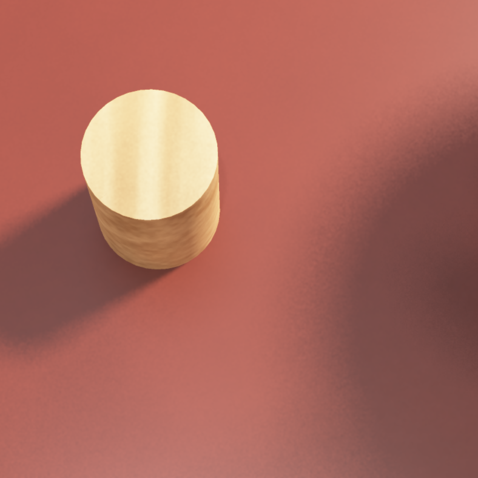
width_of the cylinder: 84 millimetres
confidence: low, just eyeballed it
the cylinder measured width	26 millimetres
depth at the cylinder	301 millimetres
